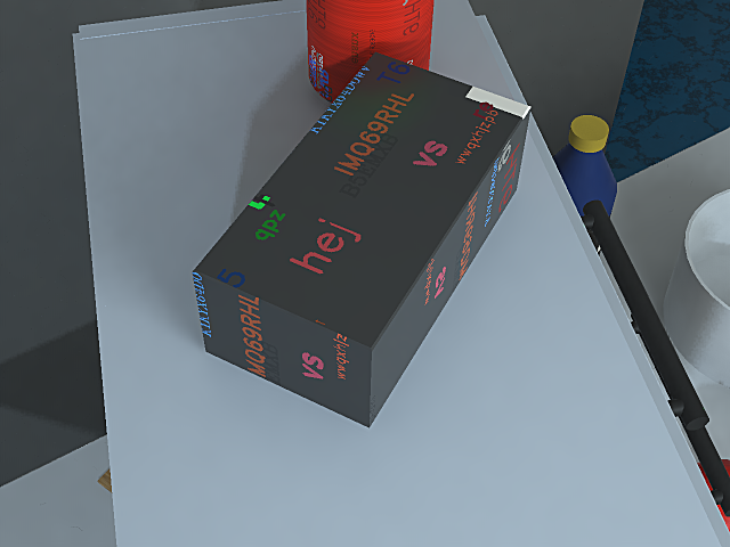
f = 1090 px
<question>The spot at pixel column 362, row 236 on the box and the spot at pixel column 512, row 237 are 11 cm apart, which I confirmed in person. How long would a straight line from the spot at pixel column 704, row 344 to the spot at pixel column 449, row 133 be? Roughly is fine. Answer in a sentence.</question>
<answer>Taking depth into account, the spot at pixel column 704, row 344 and the spot at pixel column 449, row 133 are 65 cm apart.</answer>
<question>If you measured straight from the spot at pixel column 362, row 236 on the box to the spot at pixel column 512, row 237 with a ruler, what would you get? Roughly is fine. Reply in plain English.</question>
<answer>Straight-line distance, the spot at pixel column 362, row 236 on the box to the spot at pixel column 512, row 237: 11 cm.</answer>
